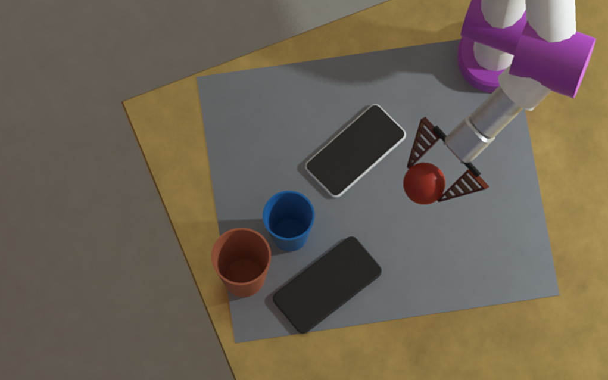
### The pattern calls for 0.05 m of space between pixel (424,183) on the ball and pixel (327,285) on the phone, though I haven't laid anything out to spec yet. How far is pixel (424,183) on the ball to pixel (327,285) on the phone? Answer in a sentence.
I'd say 0.35 m.

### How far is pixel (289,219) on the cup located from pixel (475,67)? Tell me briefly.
Somewhere around 0.36 m.

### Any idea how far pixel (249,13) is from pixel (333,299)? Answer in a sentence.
I'd say 1.09 m.

